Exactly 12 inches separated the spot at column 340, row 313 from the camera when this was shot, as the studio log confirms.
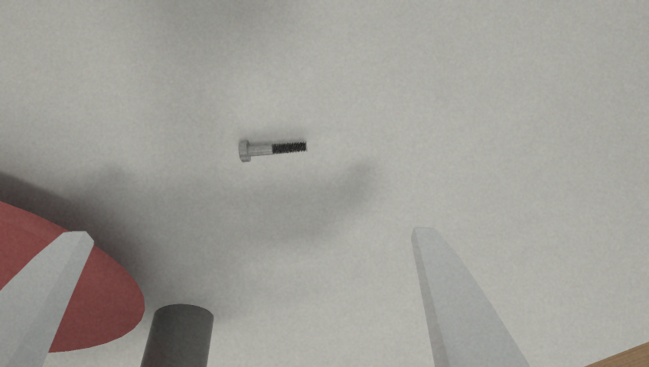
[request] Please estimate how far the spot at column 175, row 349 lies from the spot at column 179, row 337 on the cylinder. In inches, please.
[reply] 0.3
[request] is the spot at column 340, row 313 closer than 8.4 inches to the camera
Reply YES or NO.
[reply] NO
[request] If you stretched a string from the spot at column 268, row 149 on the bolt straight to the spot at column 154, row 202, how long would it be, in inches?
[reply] 3
